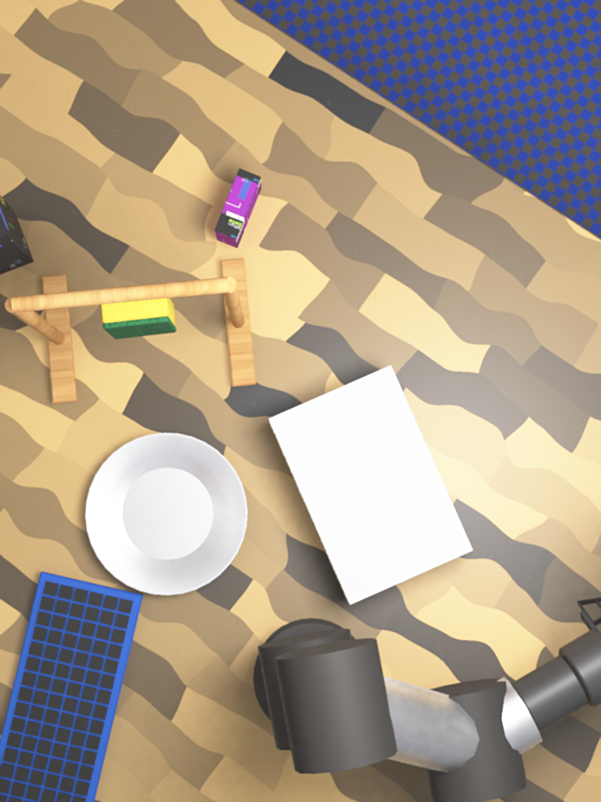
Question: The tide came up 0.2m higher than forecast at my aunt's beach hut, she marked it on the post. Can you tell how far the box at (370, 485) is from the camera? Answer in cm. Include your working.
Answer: Physical size ~ 16.2 cm
Edge pixels: (308, 512), (431, 458)
Apparent size = sqrt((431 - 308)**2 + (512 - 458)**2) = 134 px
Focal length ~ 1560 px
Distance = focal length * physical size / apparent size = 1560 * 16.2 / 134 = 188.6 cm
